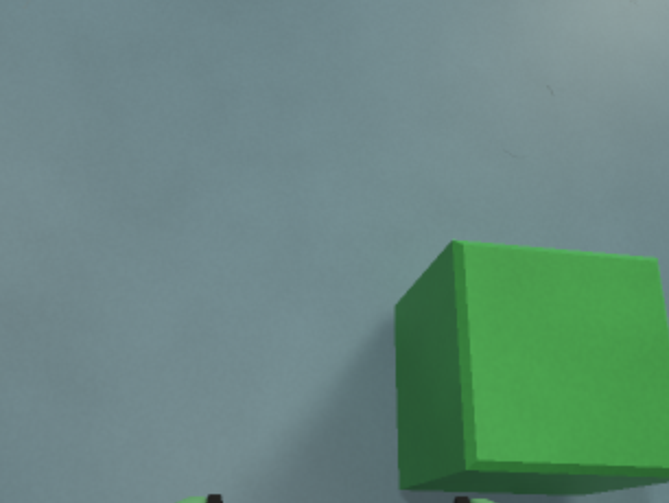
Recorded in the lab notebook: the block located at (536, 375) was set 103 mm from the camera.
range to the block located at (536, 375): 103 mm.
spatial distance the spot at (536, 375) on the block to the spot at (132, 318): 70 mm.
